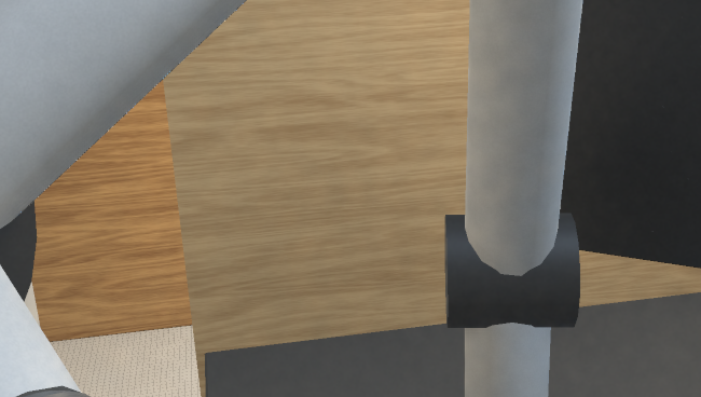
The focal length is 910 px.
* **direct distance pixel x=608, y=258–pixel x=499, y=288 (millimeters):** 405
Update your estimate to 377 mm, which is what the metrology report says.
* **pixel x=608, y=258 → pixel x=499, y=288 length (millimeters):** 377
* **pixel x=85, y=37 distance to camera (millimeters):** 214
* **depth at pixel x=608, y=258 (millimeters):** 755
